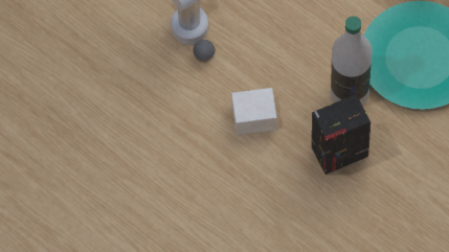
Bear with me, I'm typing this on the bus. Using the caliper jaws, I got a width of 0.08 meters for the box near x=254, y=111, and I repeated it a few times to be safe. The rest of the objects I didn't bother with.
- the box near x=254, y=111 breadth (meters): 0.08
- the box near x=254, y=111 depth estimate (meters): 5.49
